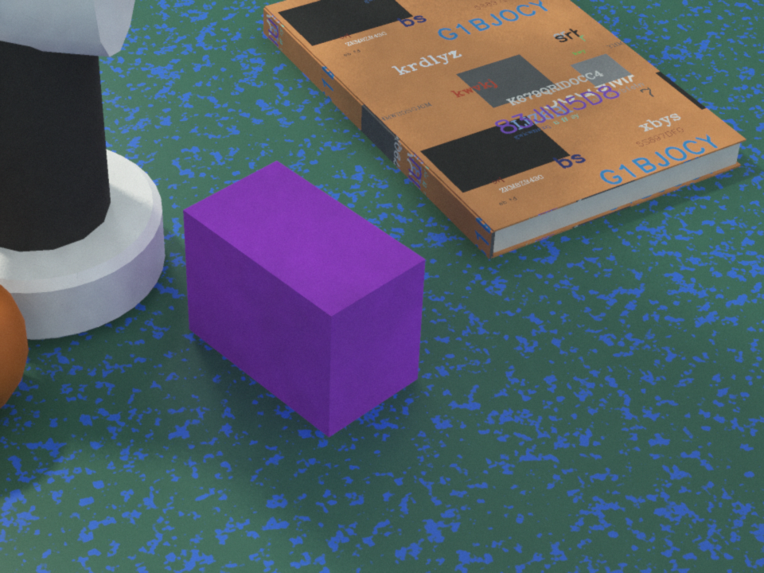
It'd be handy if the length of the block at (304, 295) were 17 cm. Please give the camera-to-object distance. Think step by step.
True size: about 12.4 cm
Edge pixels: (192, 205), (416, 378)
Size in pixels = sqrt((416 - 192)^2 + (378 - 205)^2) = 283 px
Focal length: about 1740 px
Depth = focal length * true size / size in pixels = 1740 * 12.4 / 283 = 76.2 cm
